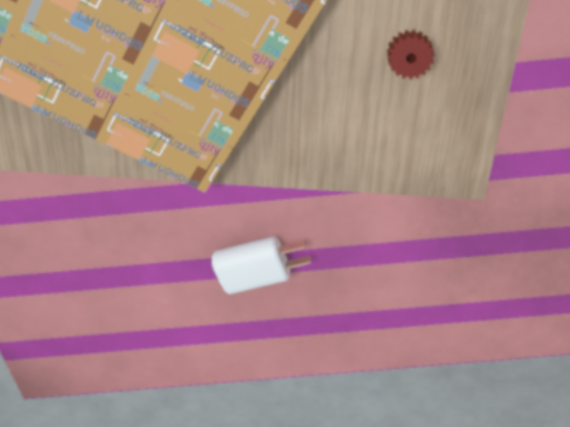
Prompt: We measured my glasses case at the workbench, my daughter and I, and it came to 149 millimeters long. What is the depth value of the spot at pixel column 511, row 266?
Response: 463 millimeters

